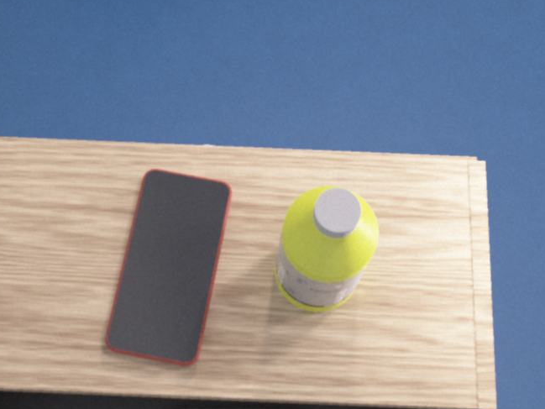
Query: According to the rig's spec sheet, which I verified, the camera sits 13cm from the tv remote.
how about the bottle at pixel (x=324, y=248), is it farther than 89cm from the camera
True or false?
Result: false
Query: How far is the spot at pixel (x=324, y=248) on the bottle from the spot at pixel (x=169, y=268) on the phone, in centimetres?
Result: 15.9cm
